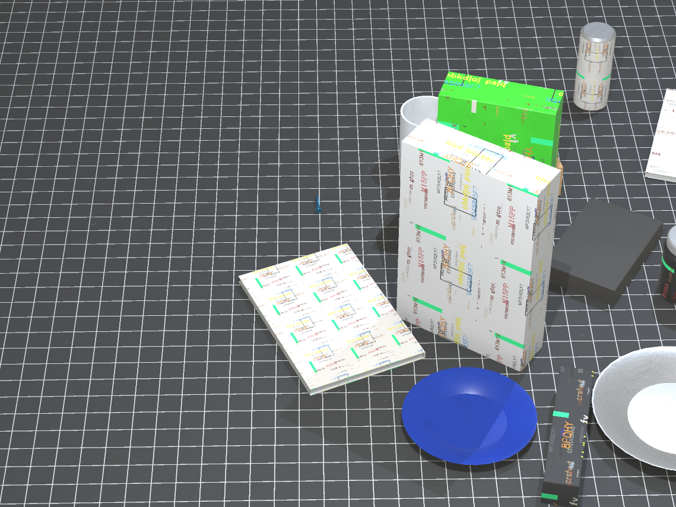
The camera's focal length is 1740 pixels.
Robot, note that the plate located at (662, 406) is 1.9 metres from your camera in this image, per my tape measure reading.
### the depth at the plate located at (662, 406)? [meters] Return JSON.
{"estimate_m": 1.9}

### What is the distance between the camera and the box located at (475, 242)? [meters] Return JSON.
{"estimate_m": 1.9}

